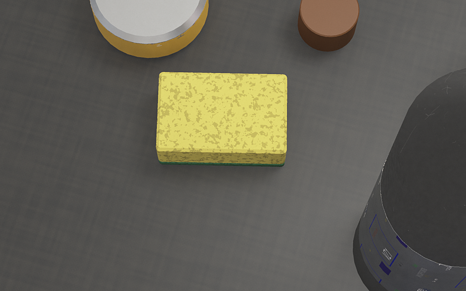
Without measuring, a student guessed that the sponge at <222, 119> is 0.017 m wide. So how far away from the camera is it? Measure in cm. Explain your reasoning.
Real size ≈ 8.9 cm
Edge pixels: (157, 118), (286, 120)
Size in the image = sqrt((286 - 157)^2 + (120 - 118)^2) = 129 px
Focal length ≈ 1150 px
Depth = focal length * real size / size in the image = 1150 * 8.9 / 129 = 79.3 cm
